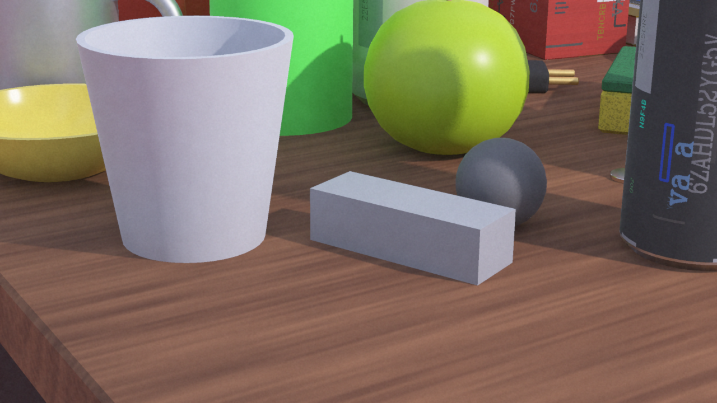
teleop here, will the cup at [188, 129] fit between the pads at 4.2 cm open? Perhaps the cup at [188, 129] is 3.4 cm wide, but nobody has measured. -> no
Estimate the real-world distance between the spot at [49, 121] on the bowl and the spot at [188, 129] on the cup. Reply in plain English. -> approx 18.2 cm
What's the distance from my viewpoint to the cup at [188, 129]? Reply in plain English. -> About 39.6 cm from the camera.
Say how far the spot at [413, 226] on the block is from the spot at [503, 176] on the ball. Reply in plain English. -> 4.6 cm
